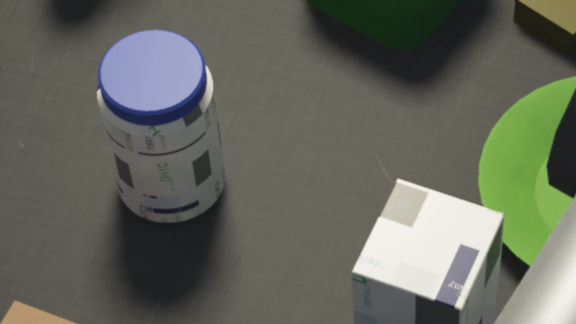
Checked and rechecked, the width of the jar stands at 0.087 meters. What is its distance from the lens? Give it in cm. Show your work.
True size ≈ 8.7 cm (from the question)
Edges: (107, 137), (216, 115)
Size in pixels = √((216 − 107)² + (137 − 115)²) = 111 px
Focal length ≈ 1820 px
Depth = focal length × true size / size in pixels = 1820 × 8.7 / 111 = 142.6 cm
